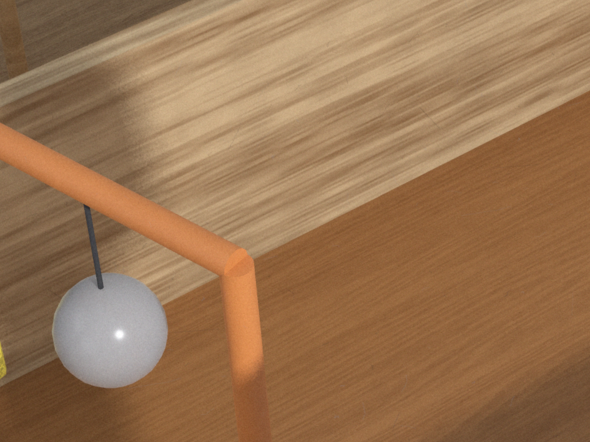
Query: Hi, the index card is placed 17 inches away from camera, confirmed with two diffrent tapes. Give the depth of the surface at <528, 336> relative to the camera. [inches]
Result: The camera depth at the surface at <528, 336> is 50 inches.
